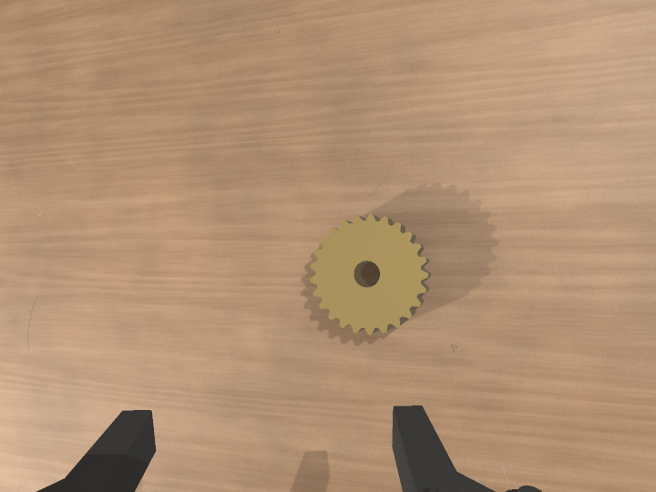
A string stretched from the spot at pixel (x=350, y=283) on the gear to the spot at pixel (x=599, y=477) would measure 118 mm.
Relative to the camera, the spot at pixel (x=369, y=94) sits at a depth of 209 mm.
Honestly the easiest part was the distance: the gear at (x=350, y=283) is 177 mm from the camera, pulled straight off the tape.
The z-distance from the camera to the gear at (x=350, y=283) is 177 mm.
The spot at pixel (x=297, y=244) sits 198 mm from the camera.
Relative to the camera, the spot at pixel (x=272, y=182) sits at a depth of 202 mm.
